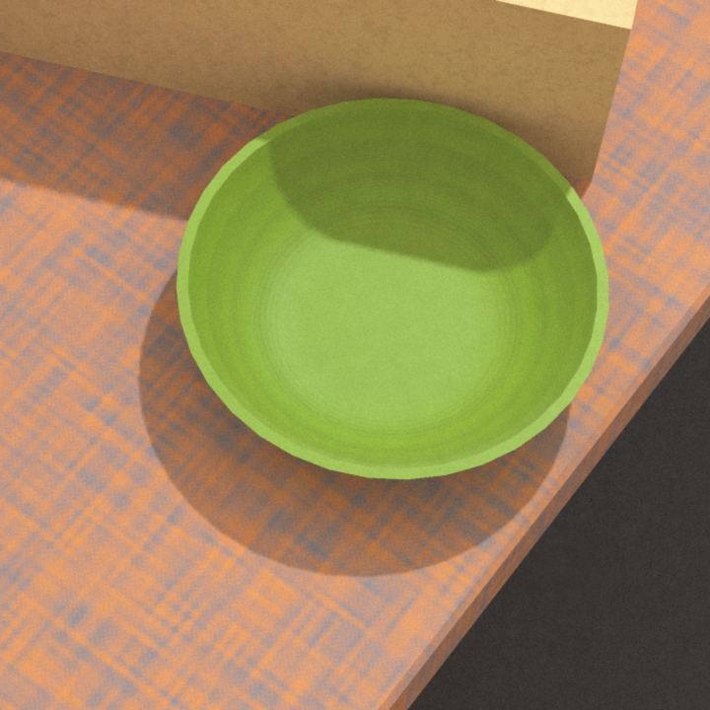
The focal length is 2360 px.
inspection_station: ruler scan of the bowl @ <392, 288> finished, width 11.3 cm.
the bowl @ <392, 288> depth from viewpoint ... 64.3 cm
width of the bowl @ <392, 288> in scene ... 11.3 cm
